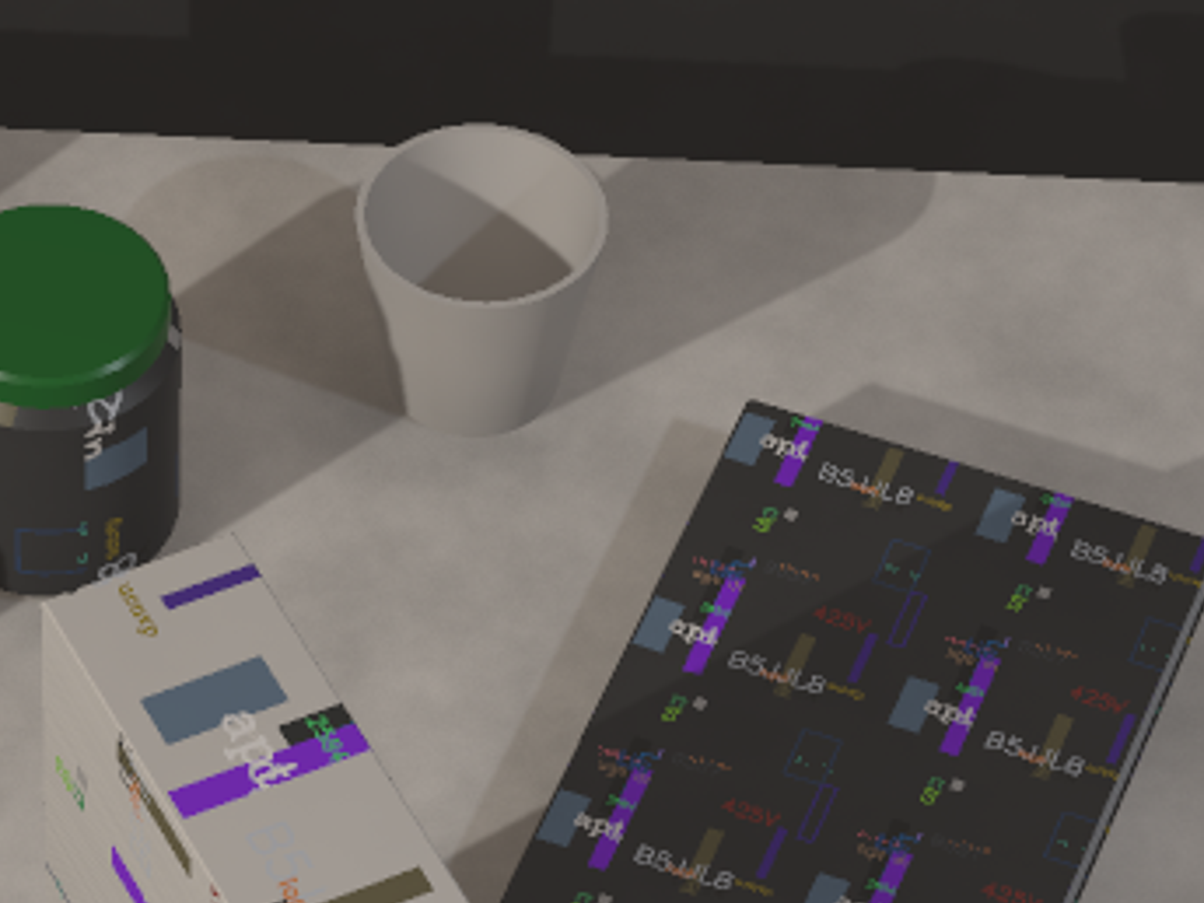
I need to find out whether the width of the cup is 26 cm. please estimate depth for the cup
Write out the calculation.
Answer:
Real size ≈ 7.5 cm
Edge pixels: (369, 281), (589, 281)
Size in the image = 589 - 369 = 220 px
Focal length ≈ 6990 px
Distance = focal length × real size / size in the image = 6990 × 7.5 / 220 = 238.3 cm
